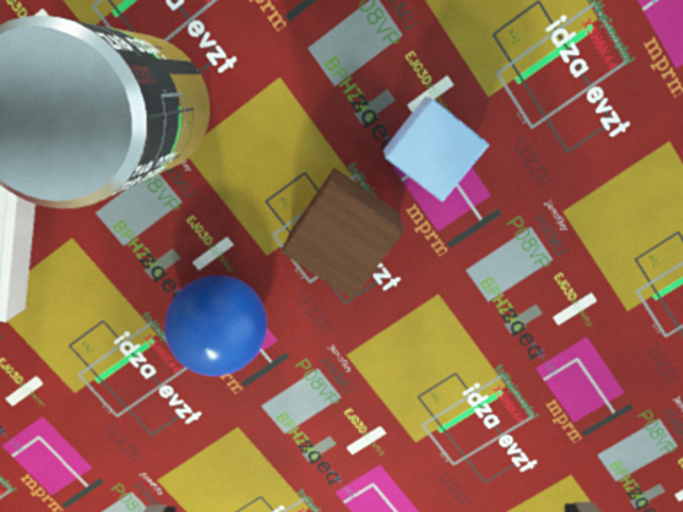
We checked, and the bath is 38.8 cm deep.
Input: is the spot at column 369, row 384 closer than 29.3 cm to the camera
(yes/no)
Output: no
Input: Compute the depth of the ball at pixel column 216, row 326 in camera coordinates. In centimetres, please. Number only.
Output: 31.7
